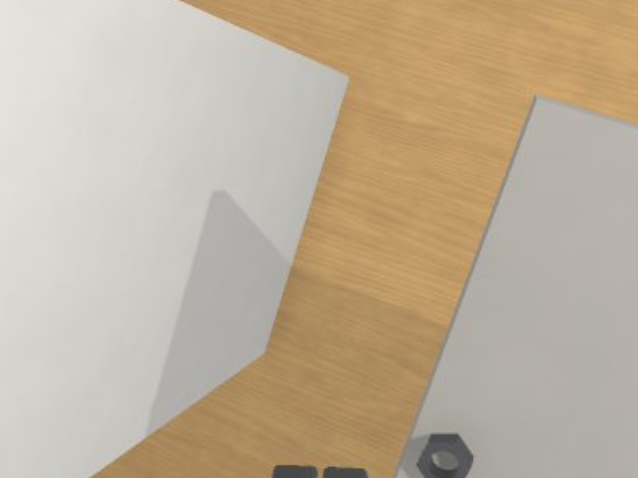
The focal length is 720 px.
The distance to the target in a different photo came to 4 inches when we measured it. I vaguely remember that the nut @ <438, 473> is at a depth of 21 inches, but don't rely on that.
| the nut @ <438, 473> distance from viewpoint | 15 inches |
